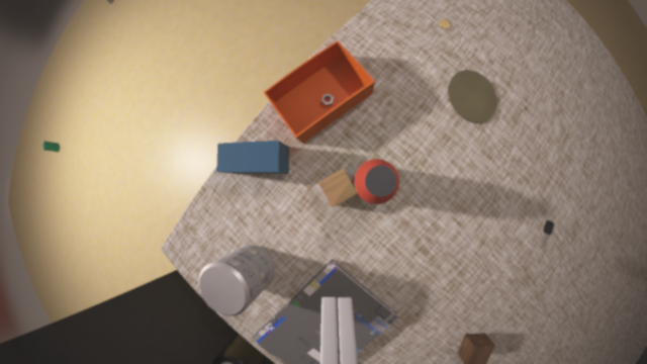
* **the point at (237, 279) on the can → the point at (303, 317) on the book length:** 5.8 inches
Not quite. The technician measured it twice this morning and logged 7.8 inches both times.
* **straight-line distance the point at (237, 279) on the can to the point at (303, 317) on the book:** 7.8 inches
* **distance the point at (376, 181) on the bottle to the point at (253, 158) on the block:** 9.2 inches
